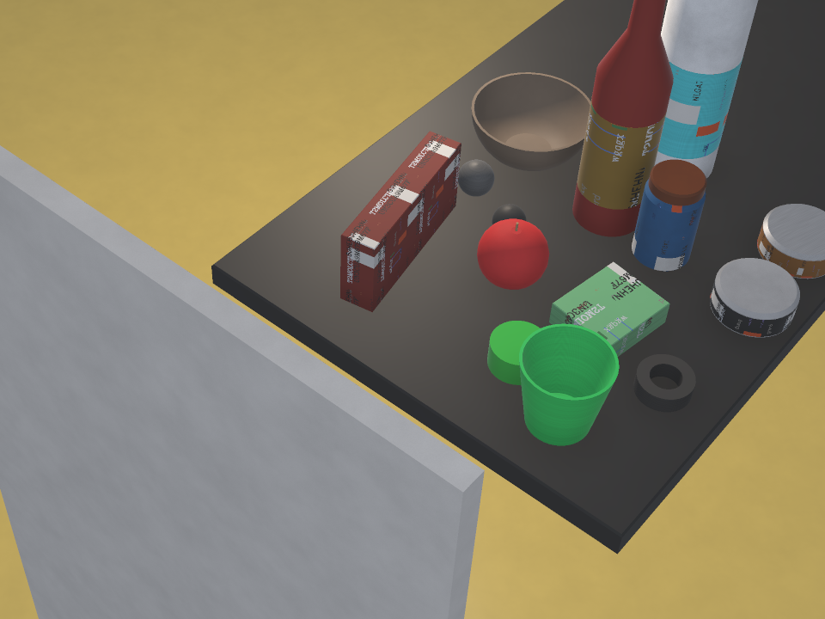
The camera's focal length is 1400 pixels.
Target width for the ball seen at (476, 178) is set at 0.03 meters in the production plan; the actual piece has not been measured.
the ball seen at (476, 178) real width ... 0.04 meters
